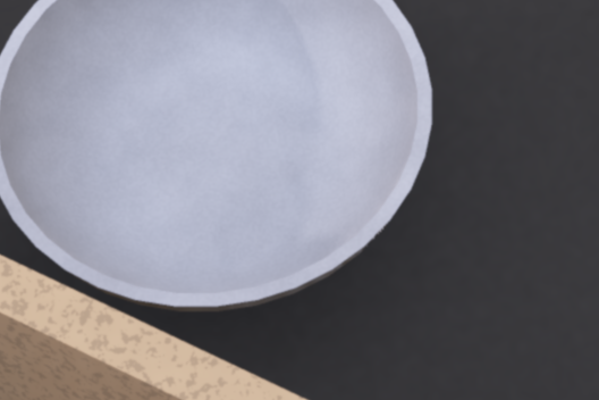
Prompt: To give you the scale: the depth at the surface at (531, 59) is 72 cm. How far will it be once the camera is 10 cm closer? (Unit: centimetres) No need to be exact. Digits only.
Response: 62

